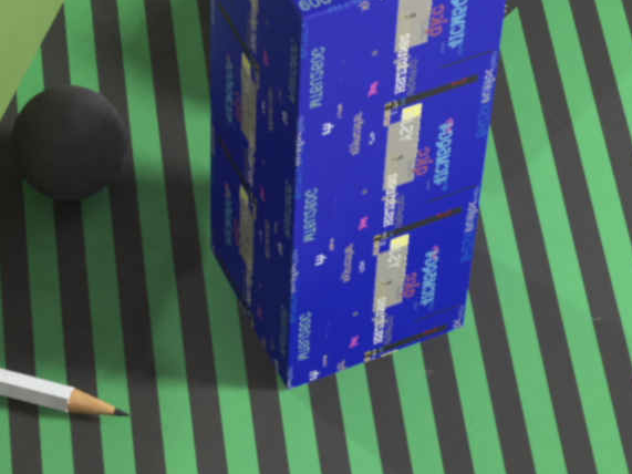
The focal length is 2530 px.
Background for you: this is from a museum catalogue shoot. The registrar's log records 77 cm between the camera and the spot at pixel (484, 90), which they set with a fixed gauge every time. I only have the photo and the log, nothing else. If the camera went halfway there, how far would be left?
38.5 cm
